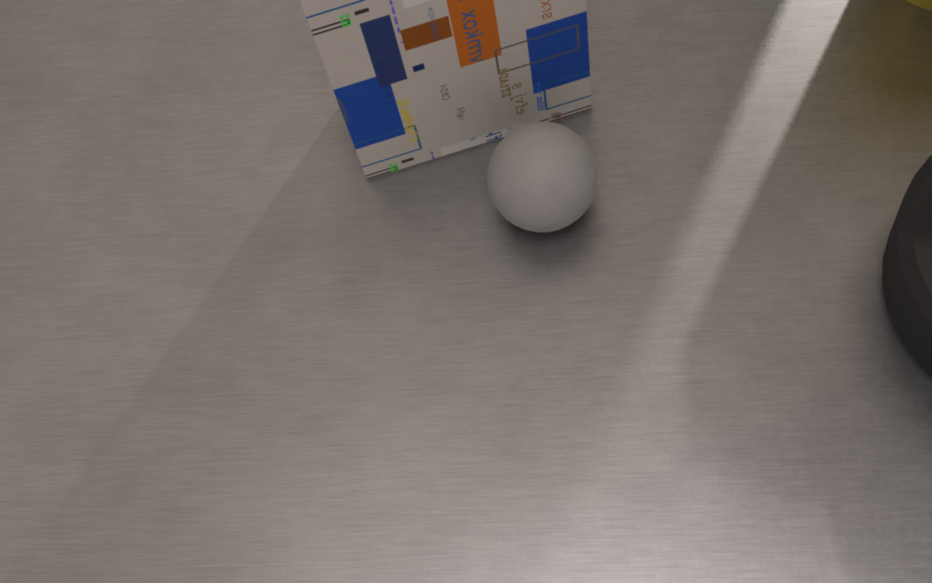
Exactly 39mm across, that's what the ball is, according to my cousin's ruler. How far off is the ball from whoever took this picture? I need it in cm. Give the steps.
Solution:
Real span ≈ 3.9 cm (your figure)
Edge pixels: (503, 215), (581, 138)
Span in pixels = √((581 - 503)² + (215 - 138)²) = 110 px
Focal length ≈ 1190 px
Depth = focal length × real span / span in pixels = 1190 × 3.9 / 110 = 42.2 cm
